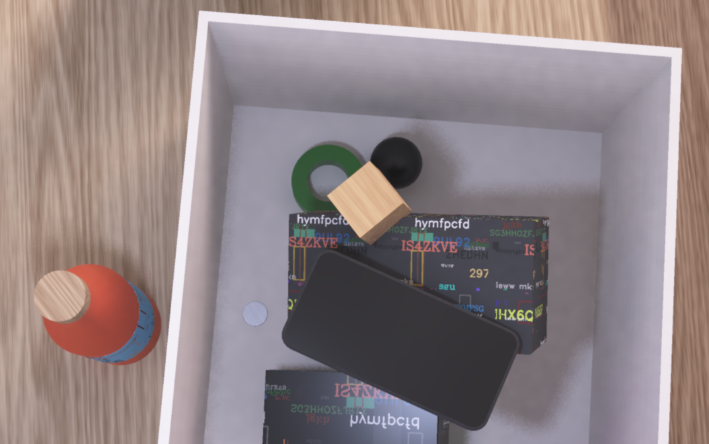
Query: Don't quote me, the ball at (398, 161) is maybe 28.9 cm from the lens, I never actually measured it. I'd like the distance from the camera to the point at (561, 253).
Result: About 102.2 cm.
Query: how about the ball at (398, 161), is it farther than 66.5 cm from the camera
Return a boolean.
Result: True
